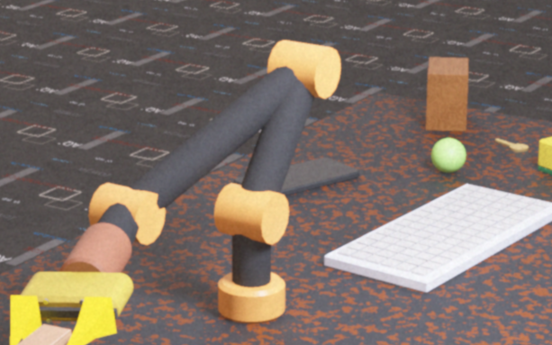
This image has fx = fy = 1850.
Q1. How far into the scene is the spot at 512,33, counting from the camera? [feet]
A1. 18.8 feet.

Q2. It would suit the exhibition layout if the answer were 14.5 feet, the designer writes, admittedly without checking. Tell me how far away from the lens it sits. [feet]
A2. 18.8 feet.

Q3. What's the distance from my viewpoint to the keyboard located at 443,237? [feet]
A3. 6.8 feet.

